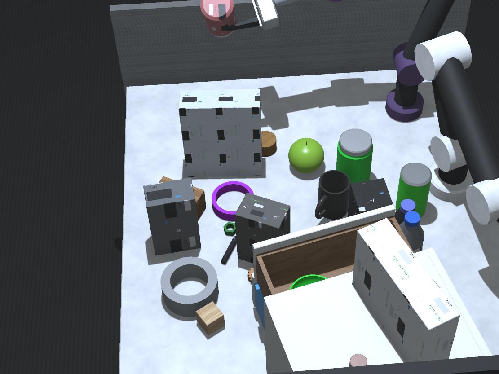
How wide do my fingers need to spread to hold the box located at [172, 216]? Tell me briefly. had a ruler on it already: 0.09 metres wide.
0.09 metres wide.

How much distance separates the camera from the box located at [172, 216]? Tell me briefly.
Depth: 1.78 metres.

